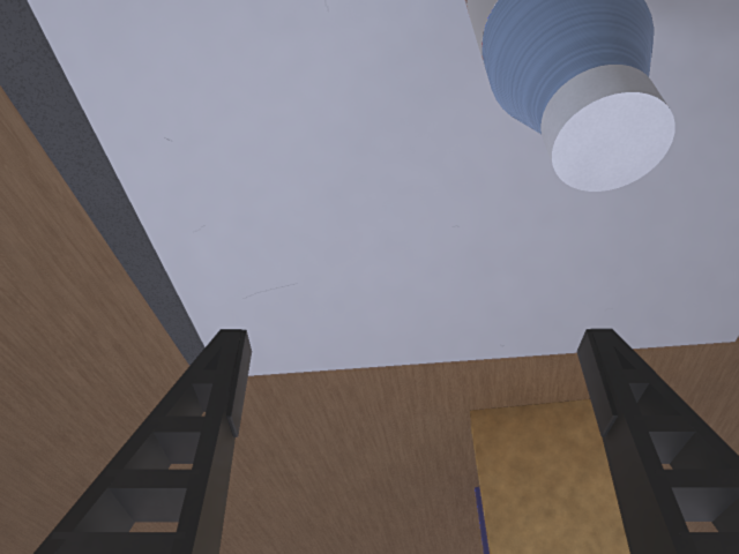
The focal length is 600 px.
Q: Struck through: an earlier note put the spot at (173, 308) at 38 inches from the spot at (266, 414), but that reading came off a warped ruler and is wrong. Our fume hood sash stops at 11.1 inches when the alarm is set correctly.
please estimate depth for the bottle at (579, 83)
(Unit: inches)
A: Around 5.9 inches
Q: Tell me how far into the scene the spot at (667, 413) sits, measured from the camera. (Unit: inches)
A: Around 4.6 inches
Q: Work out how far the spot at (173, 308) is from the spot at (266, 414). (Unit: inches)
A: Around 73.5 inches
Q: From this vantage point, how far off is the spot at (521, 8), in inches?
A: Around 6.6 inches
